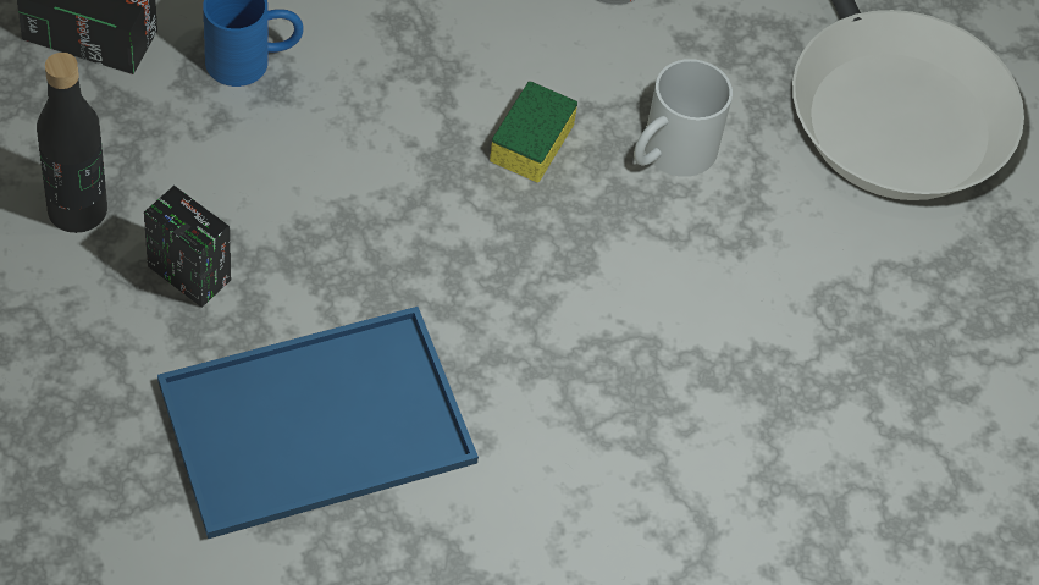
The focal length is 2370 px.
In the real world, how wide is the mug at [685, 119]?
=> 0.08 m
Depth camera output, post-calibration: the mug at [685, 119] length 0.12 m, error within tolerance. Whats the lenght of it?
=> 0.12 m
